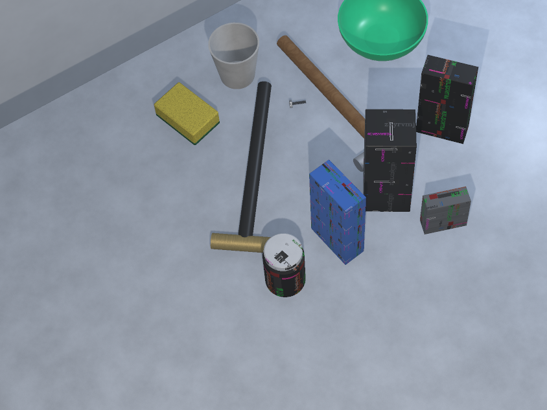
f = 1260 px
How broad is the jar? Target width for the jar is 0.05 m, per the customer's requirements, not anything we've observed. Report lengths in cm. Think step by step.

Depth ≈ 197.4 cm
Opposite edges: (263, 266), (304, 264)
Size in pixels = √((304 − 263)² + (266 − 264)²) = 41 px
Actual size = depth × size in pixels ÷ focal length = 197.4 × 41 ÷ 1260 = 6.4 cm
